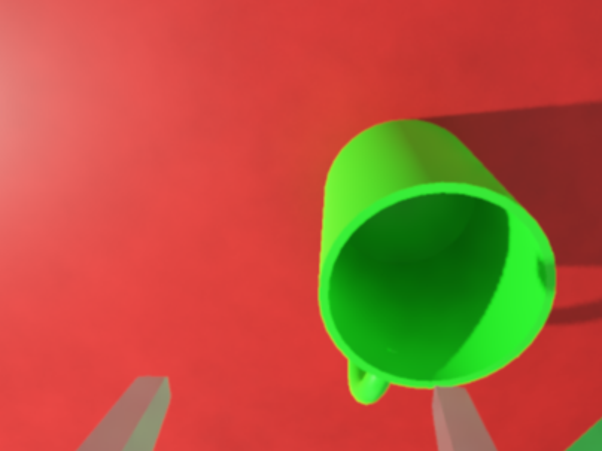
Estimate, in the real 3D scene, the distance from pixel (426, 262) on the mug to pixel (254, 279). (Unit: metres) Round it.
0.09
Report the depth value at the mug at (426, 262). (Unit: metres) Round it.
0.26
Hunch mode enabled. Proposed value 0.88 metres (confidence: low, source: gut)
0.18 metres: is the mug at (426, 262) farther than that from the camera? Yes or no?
yes
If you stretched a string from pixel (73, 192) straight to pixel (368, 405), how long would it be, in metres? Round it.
0.21
